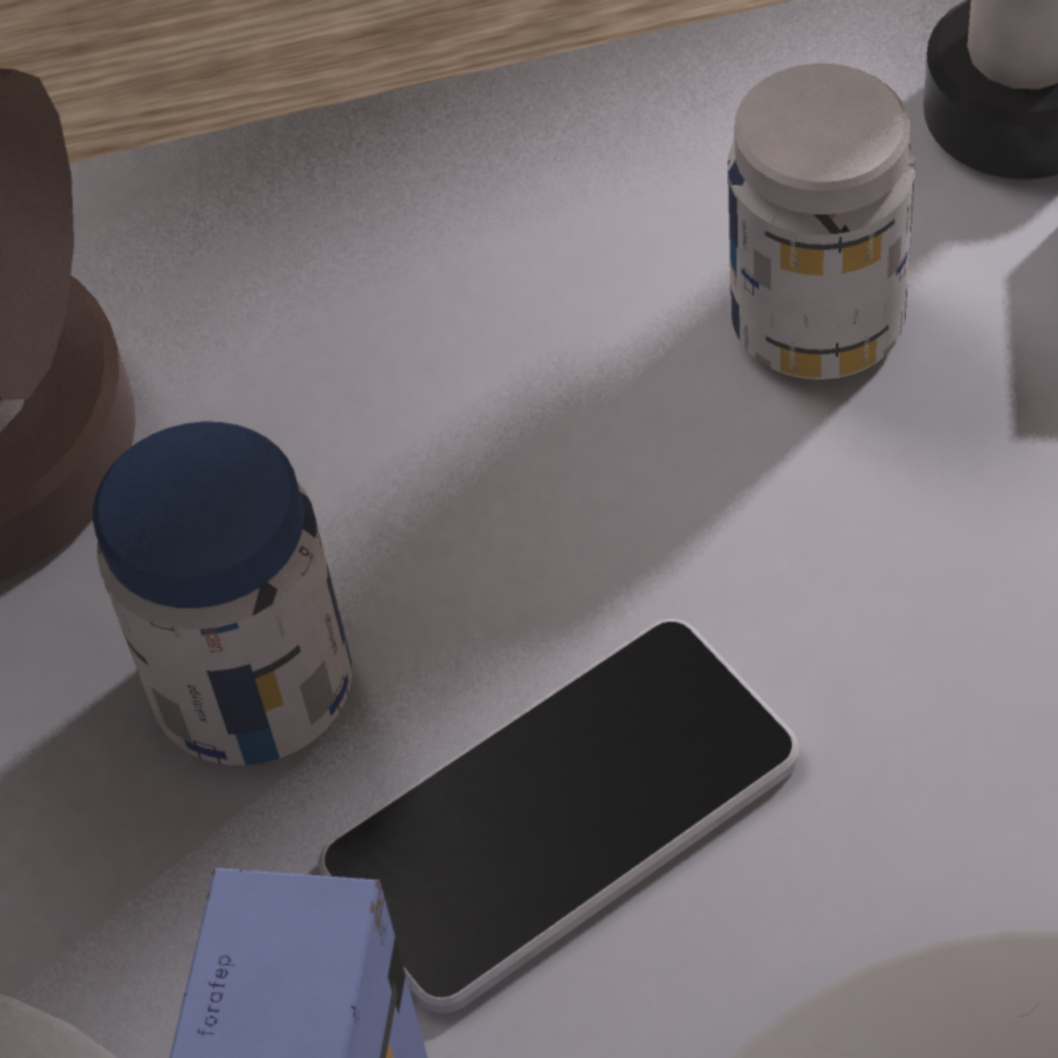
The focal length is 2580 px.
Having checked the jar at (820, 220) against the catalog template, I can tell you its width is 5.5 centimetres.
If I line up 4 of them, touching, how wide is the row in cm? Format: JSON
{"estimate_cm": 22}
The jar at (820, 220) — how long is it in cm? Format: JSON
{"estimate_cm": 10.1}
